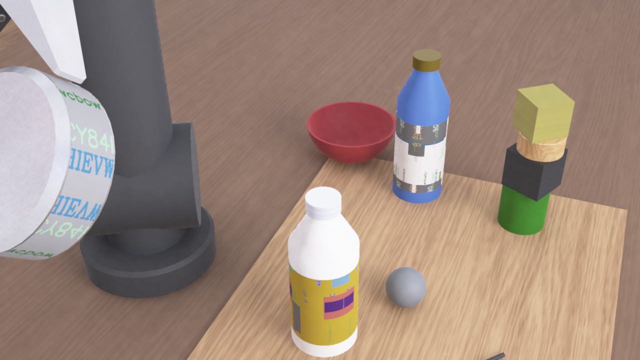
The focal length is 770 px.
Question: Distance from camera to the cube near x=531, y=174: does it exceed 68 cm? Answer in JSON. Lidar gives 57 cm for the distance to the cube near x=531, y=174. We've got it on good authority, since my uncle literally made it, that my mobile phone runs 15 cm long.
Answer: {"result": false}

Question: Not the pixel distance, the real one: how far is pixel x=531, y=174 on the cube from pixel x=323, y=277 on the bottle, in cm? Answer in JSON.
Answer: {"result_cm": 20}

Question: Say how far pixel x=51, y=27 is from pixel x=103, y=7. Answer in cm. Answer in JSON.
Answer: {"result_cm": 20}

